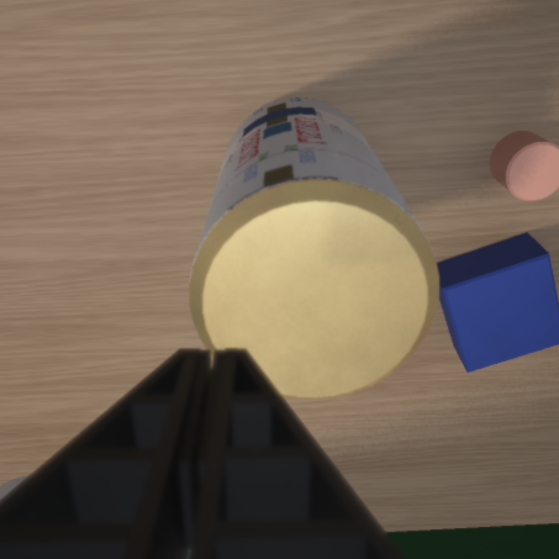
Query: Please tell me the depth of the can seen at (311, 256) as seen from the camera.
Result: ~14 cm.
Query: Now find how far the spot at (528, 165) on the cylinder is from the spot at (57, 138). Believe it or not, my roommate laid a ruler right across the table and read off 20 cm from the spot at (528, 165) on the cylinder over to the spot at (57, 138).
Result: 20 cm.
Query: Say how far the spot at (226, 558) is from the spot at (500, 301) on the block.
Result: ~22.4 cm.
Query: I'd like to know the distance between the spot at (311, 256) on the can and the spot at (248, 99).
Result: ~12.5 cm.
